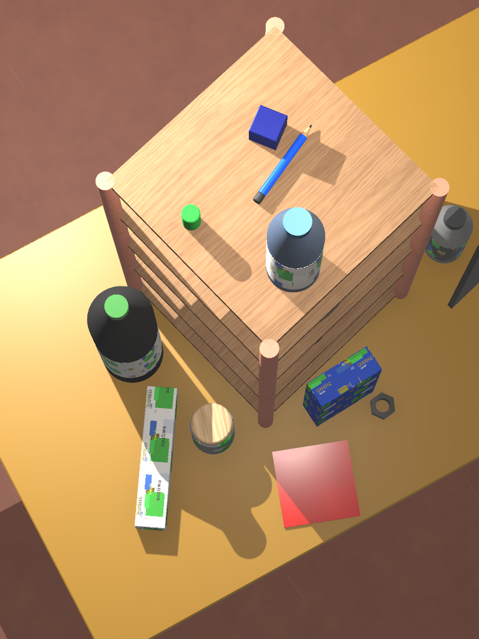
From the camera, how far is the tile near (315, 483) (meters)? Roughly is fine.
about 2.5m
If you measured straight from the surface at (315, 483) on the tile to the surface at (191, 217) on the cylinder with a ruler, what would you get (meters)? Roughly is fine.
about 0.6m
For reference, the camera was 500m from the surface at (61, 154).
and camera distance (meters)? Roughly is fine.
About 3.3m, going by the photo. Is 500m a typo?
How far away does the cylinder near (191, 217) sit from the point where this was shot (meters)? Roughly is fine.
about 2m
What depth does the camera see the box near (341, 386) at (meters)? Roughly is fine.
about 2.3m
